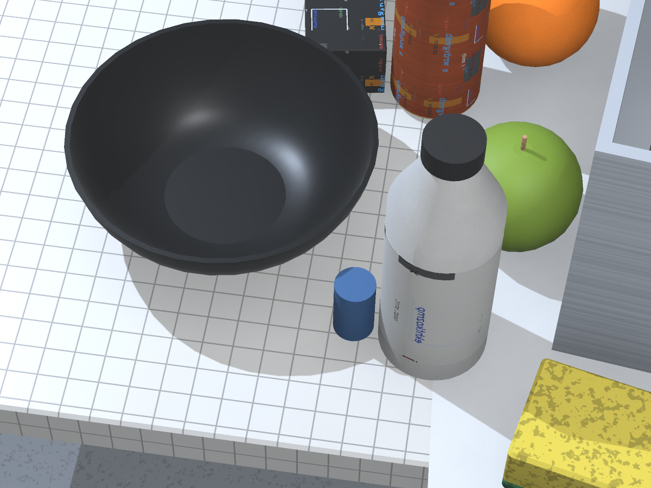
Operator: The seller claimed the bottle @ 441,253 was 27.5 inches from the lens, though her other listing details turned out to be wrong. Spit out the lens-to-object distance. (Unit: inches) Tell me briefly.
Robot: Close to 32.9 inches.
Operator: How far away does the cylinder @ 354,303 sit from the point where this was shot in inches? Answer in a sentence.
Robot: That's 36 inches.
